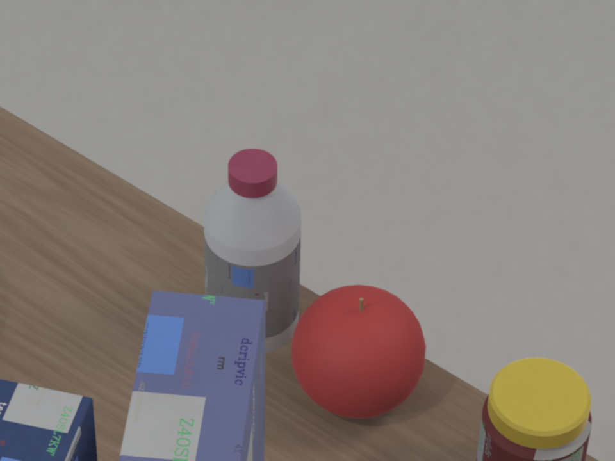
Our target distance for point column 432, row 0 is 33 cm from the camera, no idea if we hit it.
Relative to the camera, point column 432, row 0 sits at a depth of 289 cm.
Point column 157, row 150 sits 268.4 cm from the camera.
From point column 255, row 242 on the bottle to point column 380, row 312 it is 8.7 cm.
